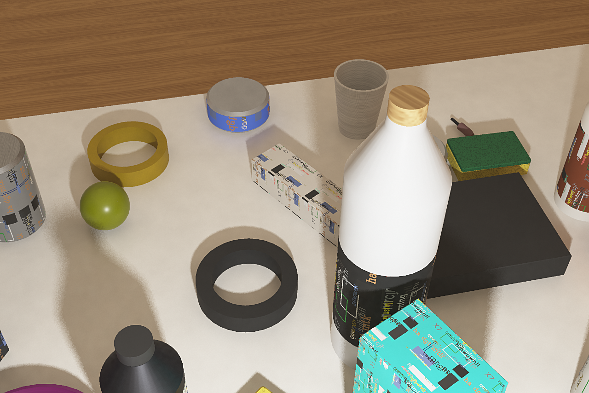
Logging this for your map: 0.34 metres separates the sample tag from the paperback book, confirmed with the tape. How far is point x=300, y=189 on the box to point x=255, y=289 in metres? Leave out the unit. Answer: 0.133
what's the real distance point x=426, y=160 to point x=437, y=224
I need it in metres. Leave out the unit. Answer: 0.065
